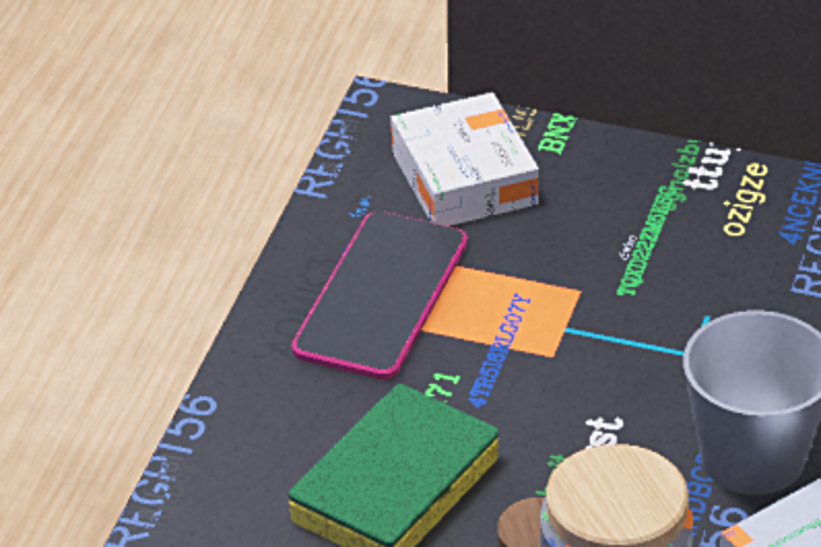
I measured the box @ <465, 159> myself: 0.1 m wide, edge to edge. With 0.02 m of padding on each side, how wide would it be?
0.14 m.
